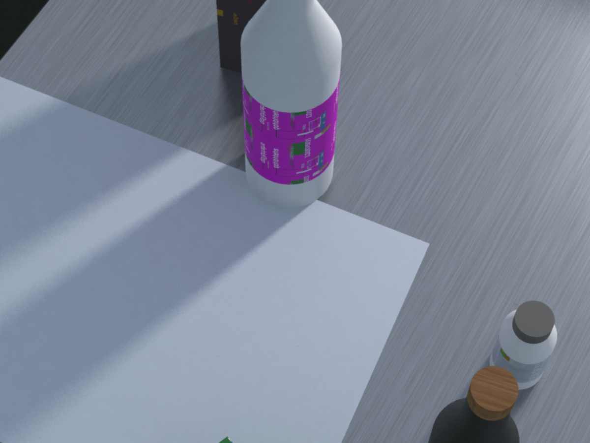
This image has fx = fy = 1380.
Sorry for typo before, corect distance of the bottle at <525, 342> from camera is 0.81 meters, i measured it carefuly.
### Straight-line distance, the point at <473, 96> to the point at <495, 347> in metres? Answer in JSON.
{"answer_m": 0.2}

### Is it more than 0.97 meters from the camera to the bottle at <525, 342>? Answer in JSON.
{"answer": false}

